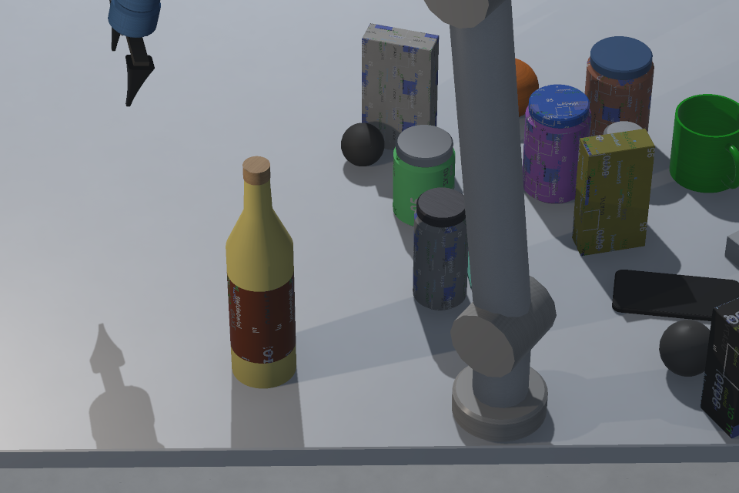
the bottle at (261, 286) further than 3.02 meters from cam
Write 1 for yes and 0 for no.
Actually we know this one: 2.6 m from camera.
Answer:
0
